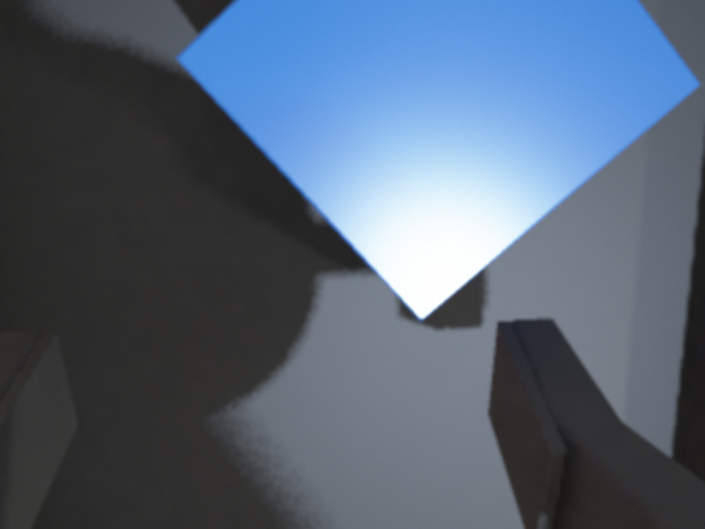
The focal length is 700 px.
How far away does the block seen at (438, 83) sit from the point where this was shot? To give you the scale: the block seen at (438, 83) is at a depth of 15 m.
It looks closer to 0.094 m, so I'd double-check that 15 m.

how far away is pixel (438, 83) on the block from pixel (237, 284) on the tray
0.074 m

